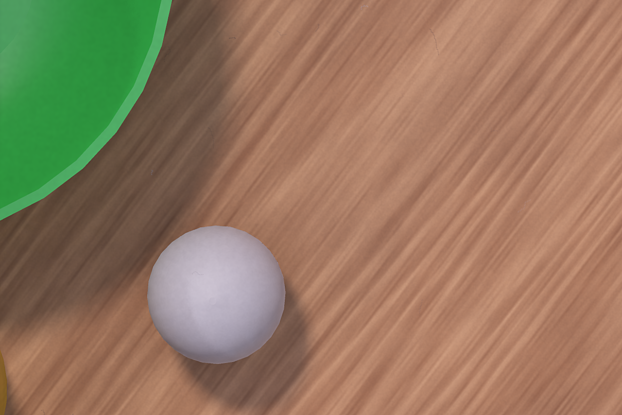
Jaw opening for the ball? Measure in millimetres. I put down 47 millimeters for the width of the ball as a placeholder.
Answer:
42 millimeters
